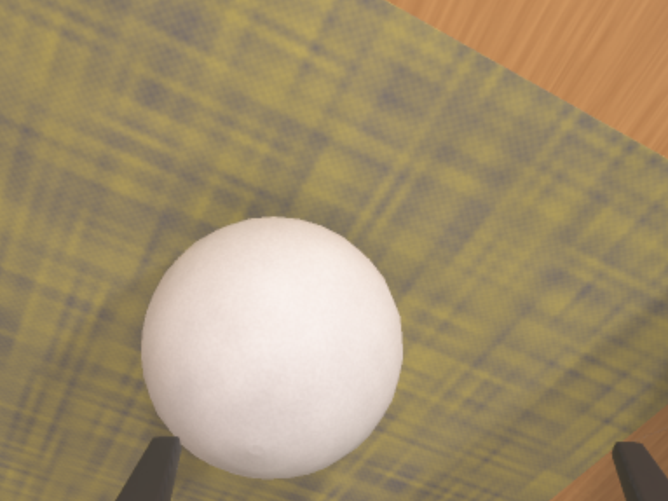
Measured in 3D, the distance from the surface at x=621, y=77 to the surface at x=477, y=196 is 46 millimetres.
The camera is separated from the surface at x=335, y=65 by 180 millimetres.
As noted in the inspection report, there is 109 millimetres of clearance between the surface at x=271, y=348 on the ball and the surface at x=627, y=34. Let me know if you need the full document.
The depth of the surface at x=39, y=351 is 244 millimetres.
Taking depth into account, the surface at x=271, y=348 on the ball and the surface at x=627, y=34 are 109 millimetres apart.
